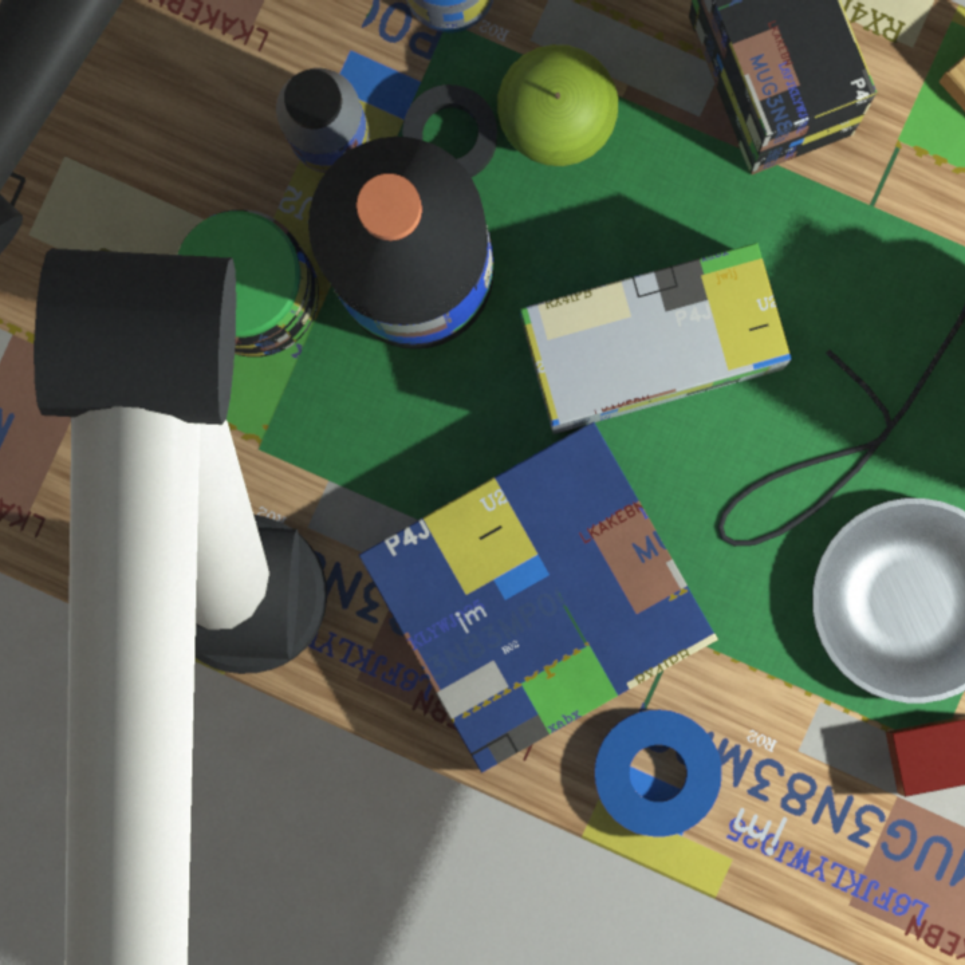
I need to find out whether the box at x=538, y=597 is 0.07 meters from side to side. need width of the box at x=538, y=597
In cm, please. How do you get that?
Distance ≈ 200.1 cm
Opposite edges: (419, 664), (655, 530)
Size in the image = √((655 − 419)² + (664 − 530)²) = 271 px
Focal length ≈ 3680 px
Physical size = distance × size in the image / focal length = 200.1 × 271 / 3680 = 14.7 cm
